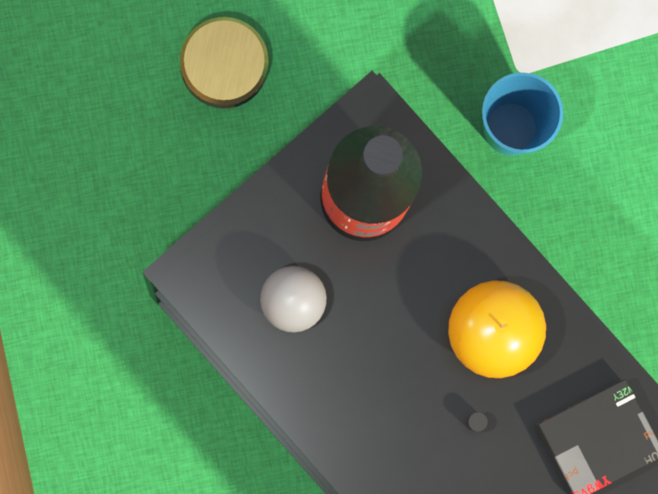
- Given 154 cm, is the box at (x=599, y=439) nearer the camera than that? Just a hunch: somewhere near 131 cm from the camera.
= No.
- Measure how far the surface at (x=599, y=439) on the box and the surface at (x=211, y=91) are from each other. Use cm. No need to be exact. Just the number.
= 55
